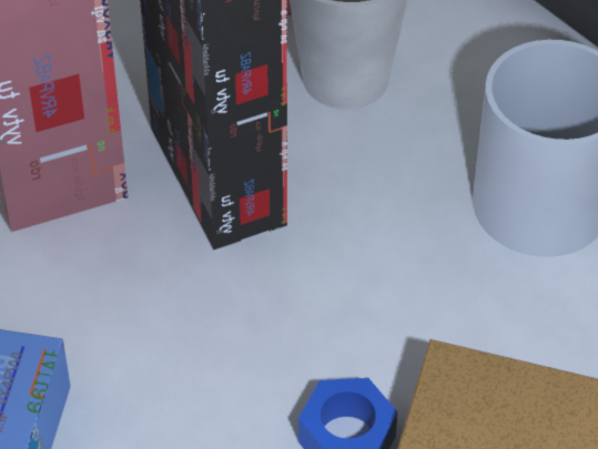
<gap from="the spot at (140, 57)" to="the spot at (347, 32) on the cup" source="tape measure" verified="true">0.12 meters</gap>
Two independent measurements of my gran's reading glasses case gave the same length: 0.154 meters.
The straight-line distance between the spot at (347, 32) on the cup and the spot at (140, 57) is 0.12 meters.
